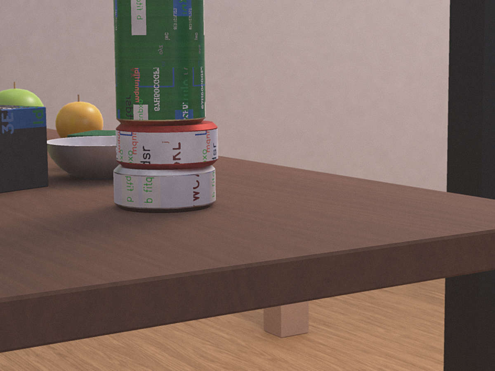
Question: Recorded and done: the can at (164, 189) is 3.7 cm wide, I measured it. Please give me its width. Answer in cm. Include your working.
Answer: Physical size: about 3.7 cm (your figure)
So the width is 3.7 cm.
